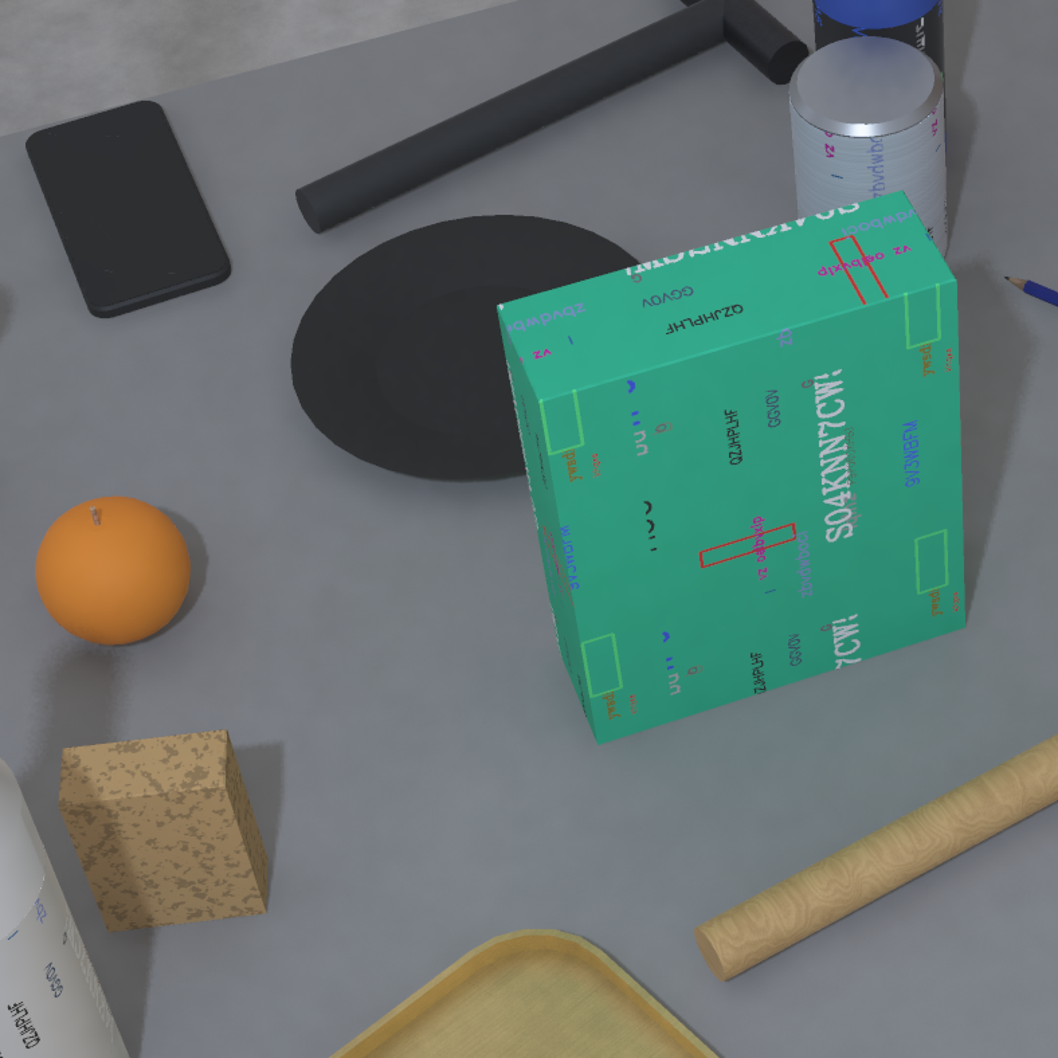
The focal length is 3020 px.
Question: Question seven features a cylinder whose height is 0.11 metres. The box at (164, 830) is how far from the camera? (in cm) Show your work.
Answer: Physical span ~ 7.2 cm
Opposite edges: (73, 841), (254, 820)
Span in pixels = sqrt((254 - 73)**2 + (841 - 820)**2) = 182 px
Distance = focal length * physical span / span in pixels = 3020 * 7.2 / 182 = 119.5 cm
